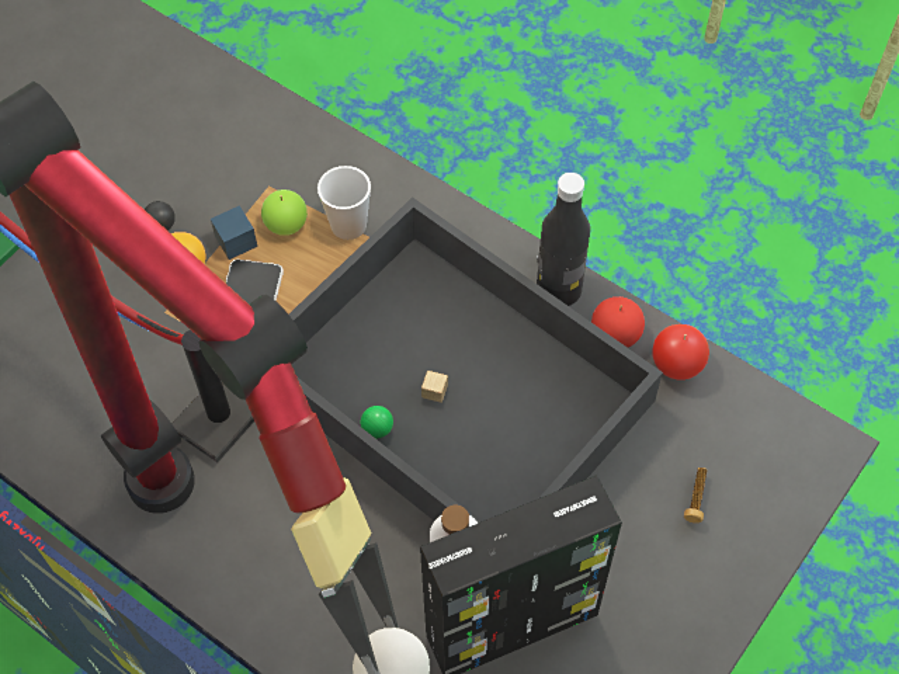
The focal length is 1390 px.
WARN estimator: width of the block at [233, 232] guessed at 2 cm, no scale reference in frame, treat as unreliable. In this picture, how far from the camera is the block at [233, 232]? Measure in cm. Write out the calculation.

Real size: about 4.6 cm
Opposite edges: (218, 239), (250, 225)
Apparent size = sqrt((250 - 218)^2 + (239 - 225)^2) = 35 px
Distance = focal length * real size / apparent size = 1390 * 4.6 / 35 = 182.7 cm
